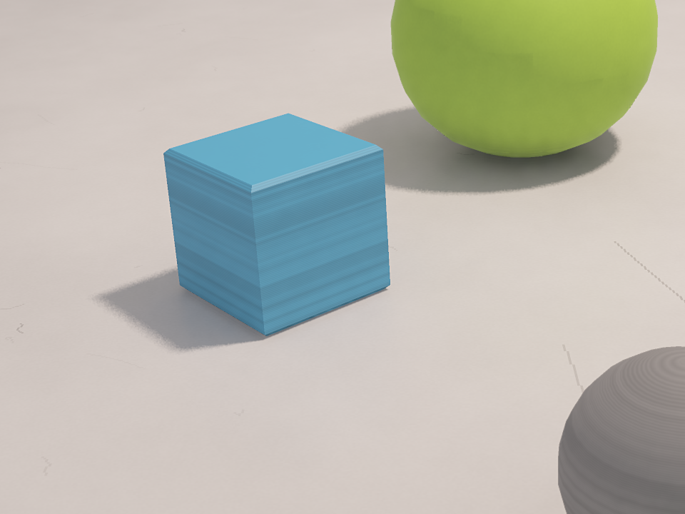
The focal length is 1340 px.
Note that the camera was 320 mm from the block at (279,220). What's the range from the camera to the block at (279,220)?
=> It's 320 mm away.
